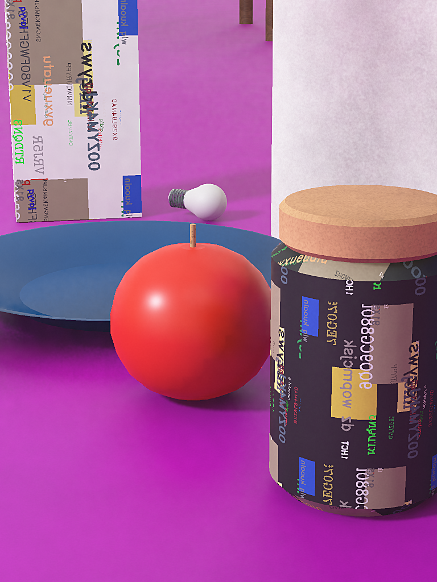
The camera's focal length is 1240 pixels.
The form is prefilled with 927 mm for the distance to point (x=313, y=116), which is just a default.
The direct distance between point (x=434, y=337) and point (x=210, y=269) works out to 129 mm.
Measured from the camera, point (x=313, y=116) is 785 mm away.
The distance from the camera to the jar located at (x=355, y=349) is 426 mm.
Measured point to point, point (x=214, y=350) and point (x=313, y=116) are 300 mm apart.
